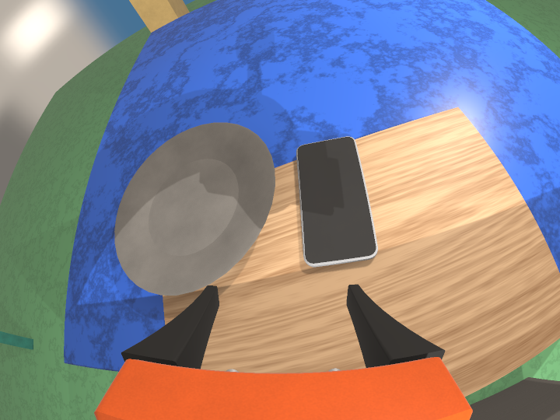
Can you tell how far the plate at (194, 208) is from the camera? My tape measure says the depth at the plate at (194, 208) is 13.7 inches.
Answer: The stated value is 13.7 inches.
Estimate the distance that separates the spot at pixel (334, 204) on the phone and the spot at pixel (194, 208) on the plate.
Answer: 7.1 inches
